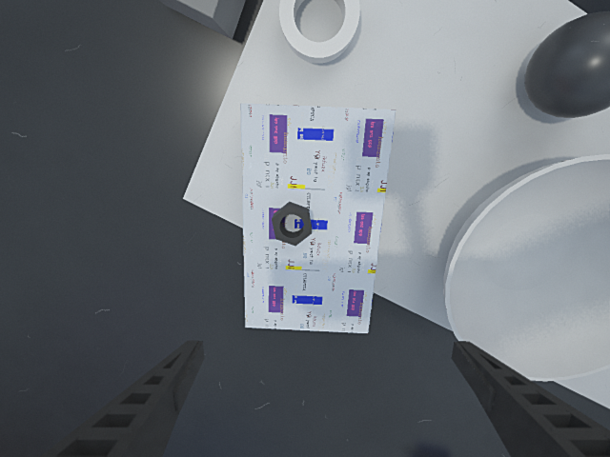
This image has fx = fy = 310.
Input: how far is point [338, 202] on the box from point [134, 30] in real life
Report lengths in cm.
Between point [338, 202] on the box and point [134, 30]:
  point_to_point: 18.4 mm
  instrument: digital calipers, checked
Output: It looks closer to 18.4 centimetres, so I'd double-check that 18.4 mm.
